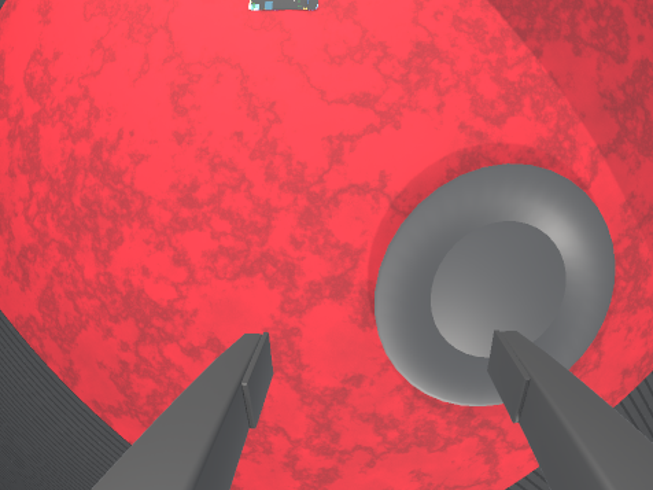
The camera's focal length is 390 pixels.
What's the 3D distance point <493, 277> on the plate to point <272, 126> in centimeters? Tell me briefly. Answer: Taking depth into account, point <493, 277> on the plate and point <272, 126> are 21.2 cm apart.
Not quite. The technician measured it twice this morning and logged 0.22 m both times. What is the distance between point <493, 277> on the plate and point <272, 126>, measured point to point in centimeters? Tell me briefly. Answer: Measured in 3D, the distance from point <493, 277> on the plate to point <272, 126> is 22 cm.
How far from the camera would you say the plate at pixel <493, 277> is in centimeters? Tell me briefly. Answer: The camera sees the plate at pixel <493, 277> at a depth of 30.8 cm.
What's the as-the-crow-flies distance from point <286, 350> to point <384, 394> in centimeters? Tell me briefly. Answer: A straight line from point <286, 350> to point <384, 394> would be 10.3 cm long.
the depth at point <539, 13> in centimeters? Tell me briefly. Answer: Seen from the camera, point <539, 13> lies at a depth of 25 cm.
